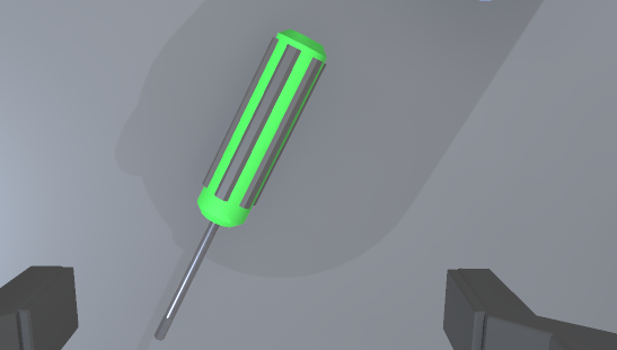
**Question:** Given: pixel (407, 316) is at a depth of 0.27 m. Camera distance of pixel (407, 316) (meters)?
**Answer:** 0.27 m

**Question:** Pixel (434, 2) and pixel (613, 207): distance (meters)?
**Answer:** approx. 0.143 m

